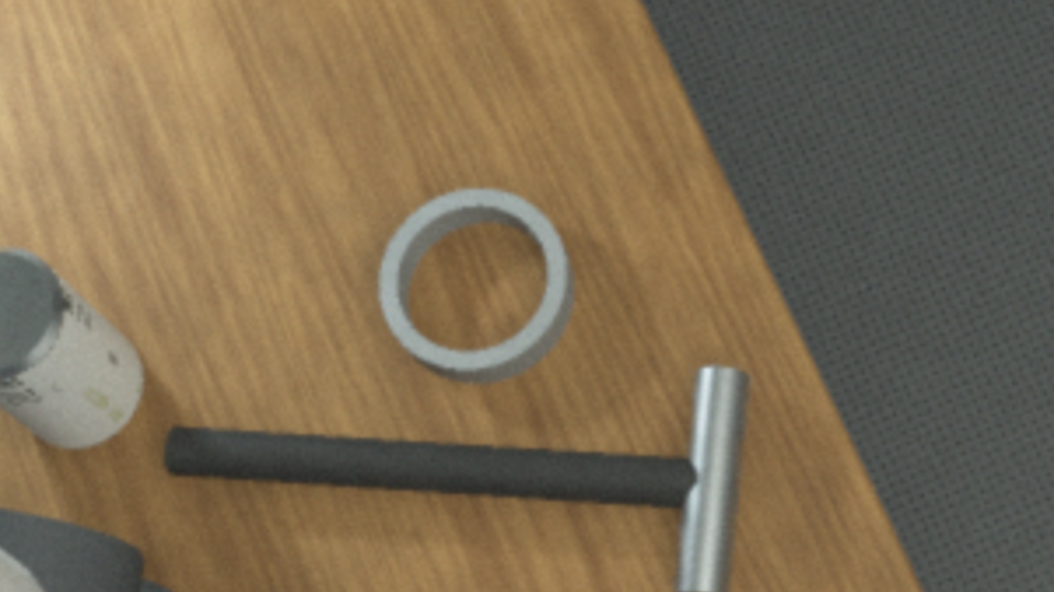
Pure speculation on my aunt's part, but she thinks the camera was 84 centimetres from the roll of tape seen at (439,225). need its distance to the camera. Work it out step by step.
Real size ≈ 9.3 cm
Edge pixels: (401, 342), (550, 231)
Size in pixels = √((550 − 401)² + (342 − 231)²) = 186 px
Focal length ≈ 2740 px
Distance from the camera = focal length × real size / size in pixels = 2740 × 9.3 / 186 = 137.0 cm
